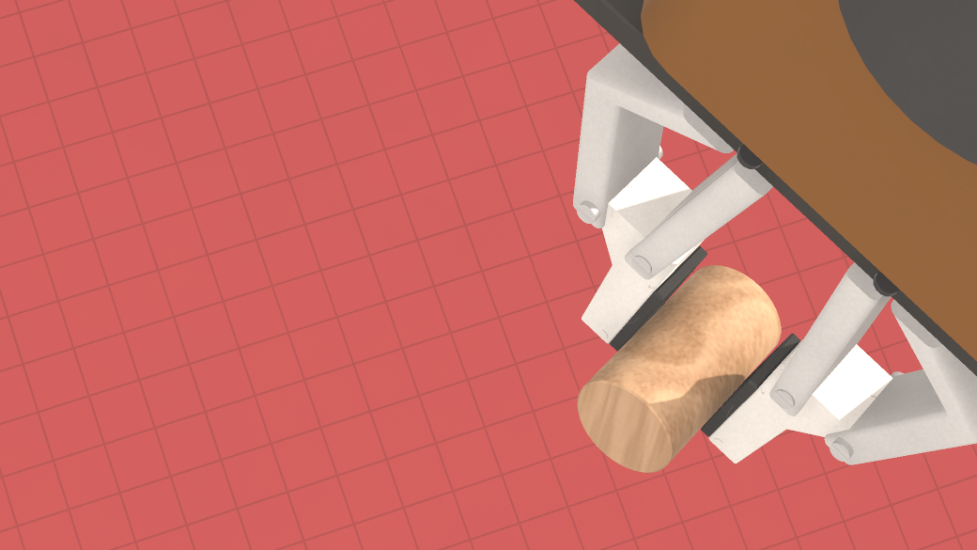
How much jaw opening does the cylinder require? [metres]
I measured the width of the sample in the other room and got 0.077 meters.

0.023

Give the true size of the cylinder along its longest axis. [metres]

0.049

